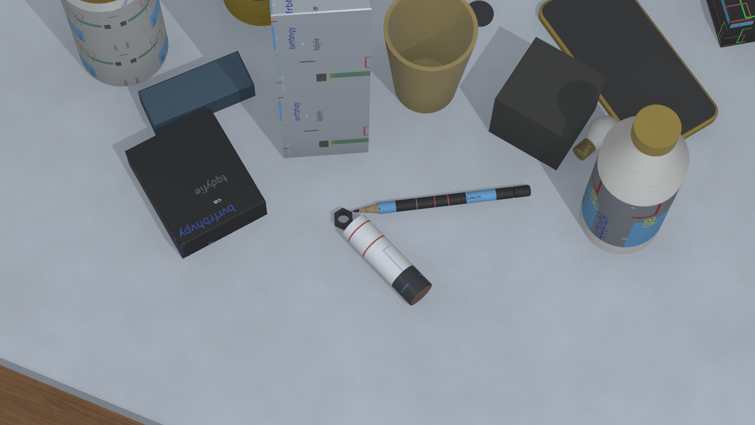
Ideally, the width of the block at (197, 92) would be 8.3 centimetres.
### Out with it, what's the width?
approx. 3.2 centimetres

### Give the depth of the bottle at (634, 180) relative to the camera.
approx. 107.8 centimetres

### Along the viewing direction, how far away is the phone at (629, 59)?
approx. 123.4 centimetres

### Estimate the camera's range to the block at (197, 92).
approx. 120.4 centimetres

